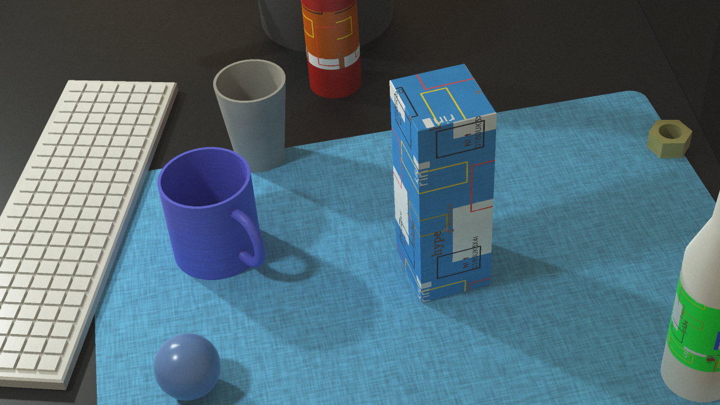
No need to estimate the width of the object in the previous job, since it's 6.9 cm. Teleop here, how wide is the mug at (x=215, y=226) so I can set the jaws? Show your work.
Depth ≈ 102.4 cm
Opposite edges: (166, 224), (255, 203)
Size in pixels = √((255 − 166)² + (224 − 203)²) = 91 px
Focal length ≈ 1100 px
Actual size = depth × size in pixels ÷ focal length = 102.4 × 91 ÷ 1100 = 8.5 cm
